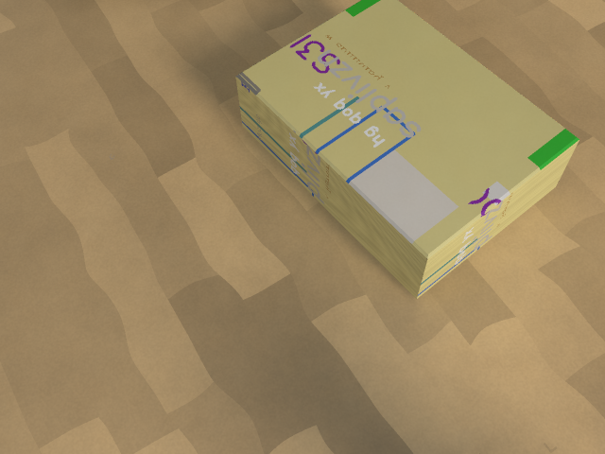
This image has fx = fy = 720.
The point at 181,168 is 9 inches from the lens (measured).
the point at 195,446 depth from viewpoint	7 inches
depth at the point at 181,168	9 inches
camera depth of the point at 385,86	8 inches
